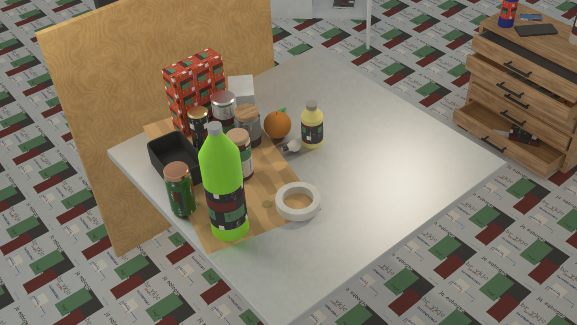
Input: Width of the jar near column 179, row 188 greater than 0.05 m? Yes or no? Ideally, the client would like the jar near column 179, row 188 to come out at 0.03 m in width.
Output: Yes
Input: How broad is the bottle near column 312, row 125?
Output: Probably around 0.06 m.
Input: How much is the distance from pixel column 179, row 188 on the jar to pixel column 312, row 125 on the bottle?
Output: The distance is about 0.39 m.
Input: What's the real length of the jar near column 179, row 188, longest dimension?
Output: I'd put the jar near column 179, row 188 at 0.14 m.
